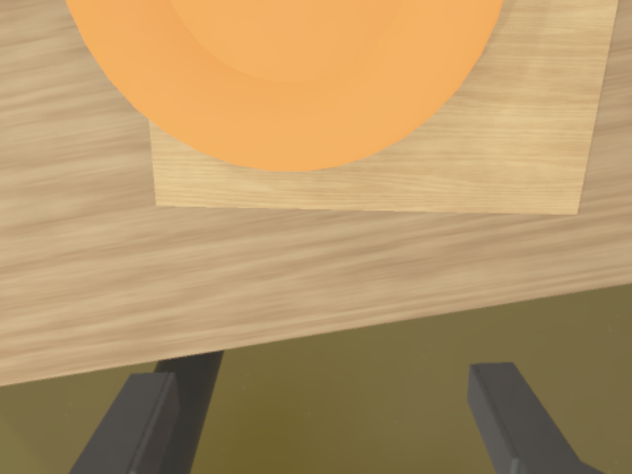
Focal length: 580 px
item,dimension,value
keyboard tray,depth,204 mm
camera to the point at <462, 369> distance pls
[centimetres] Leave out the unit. 124.1
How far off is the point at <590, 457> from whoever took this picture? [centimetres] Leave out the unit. 132.7
